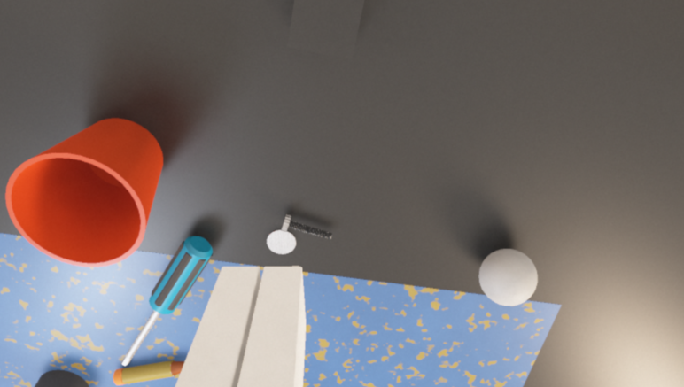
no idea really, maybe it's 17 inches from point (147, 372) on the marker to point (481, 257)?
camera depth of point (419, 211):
17 inches.
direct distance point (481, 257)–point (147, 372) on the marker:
12.5 inches.
